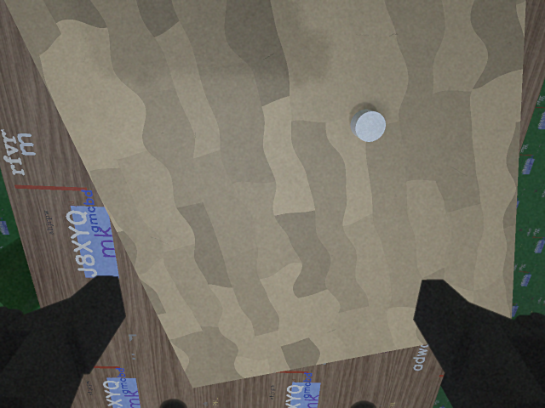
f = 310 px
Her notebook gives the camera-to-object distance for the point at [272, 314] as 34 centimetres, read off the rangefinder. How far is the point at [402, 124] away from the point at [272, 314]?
22.9 centimetres.
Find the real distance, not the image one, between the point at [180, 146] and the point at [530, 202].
127.5 centimetres.
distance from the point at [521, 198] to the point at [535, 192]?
4.6 centimetres.
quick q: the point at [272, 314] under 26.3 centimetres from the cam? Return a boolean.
False
